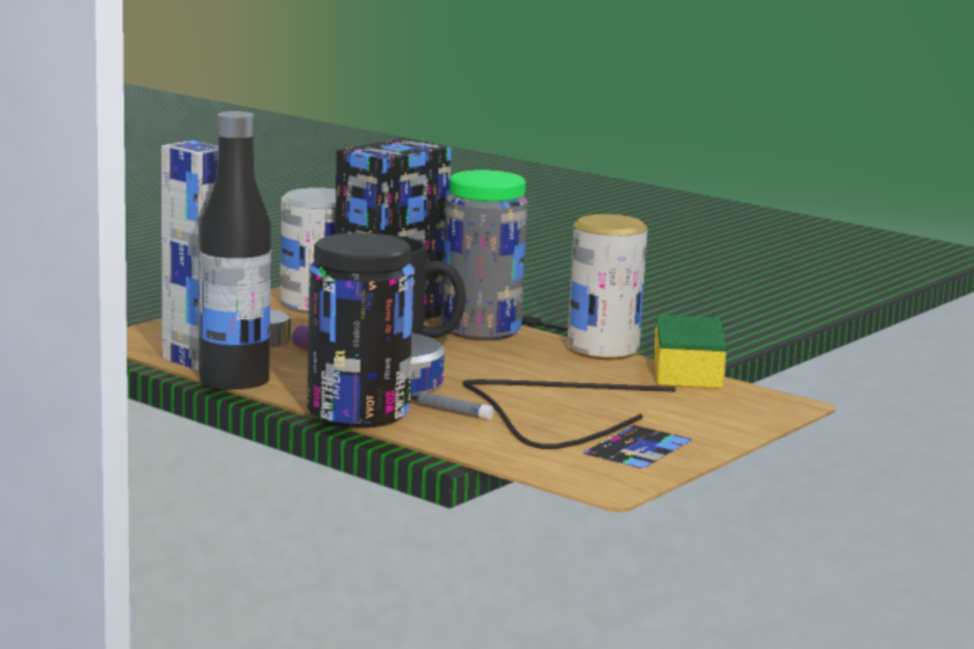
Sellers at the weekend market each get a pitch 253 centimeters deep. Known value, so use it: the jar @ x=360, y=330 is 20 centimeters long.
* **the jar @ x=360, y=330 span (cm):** 20
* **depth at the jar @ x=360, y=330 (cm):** 199
